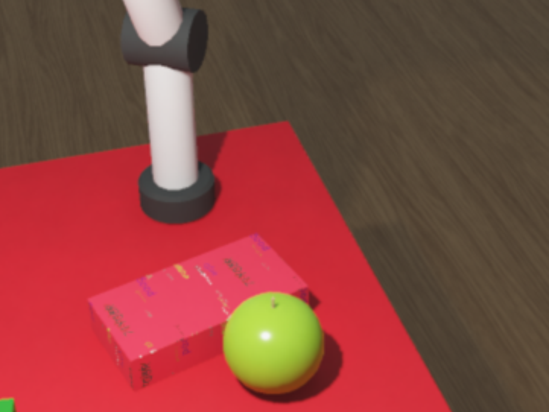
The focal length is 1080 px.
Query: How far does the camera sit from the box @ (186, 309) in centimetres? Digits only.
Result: 94.3
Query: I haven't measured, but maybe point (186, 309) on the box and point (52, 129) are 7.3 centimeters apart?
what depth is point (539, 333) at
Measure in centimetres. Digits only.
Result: 223.4
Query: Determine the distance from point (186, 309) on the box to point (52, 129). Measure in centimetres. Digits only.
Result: 201.3
